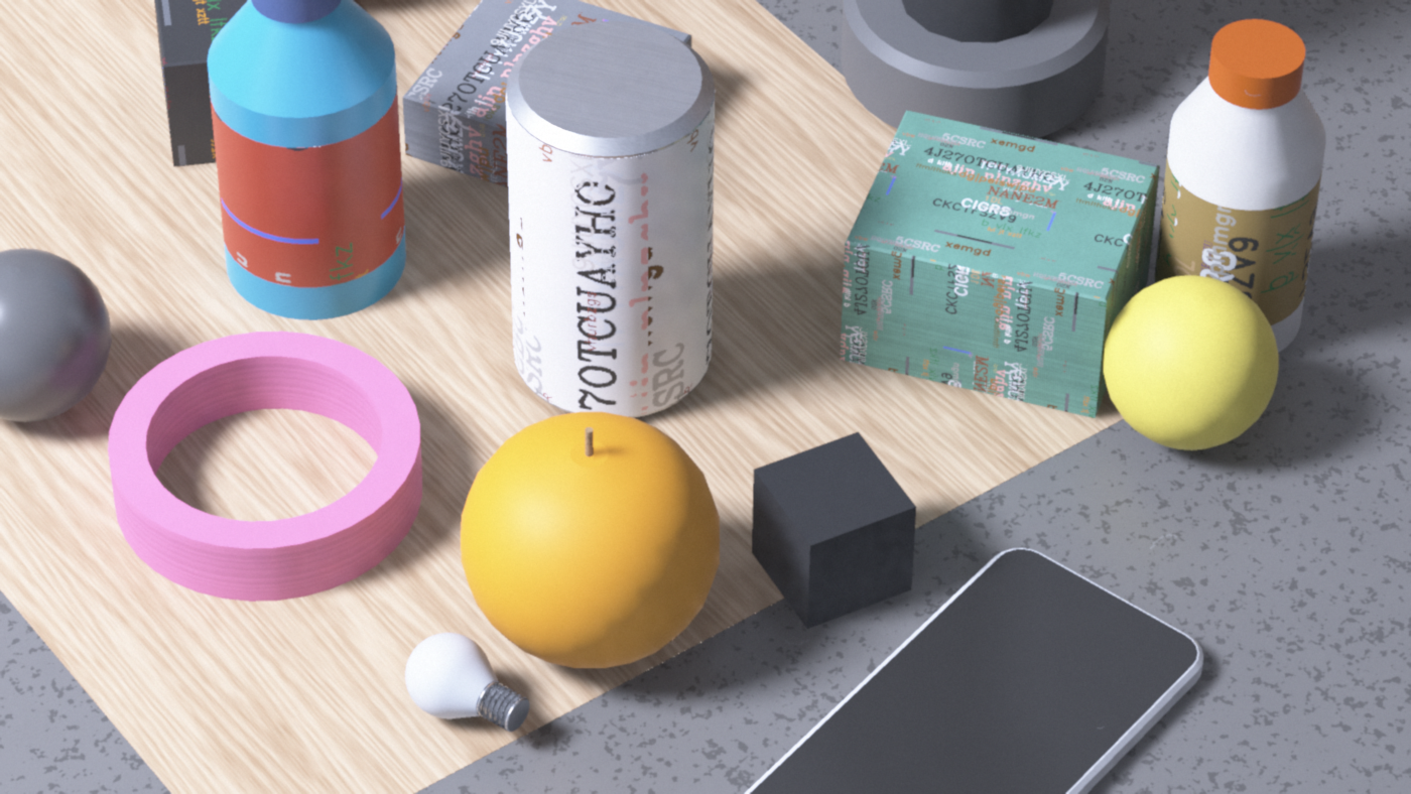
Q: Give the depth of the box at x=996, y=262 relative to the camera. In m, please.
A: 1.41 meters
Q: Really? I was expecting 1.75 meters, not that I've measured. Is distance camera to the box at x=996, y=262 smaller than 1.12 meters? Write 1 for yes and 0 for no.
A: 0
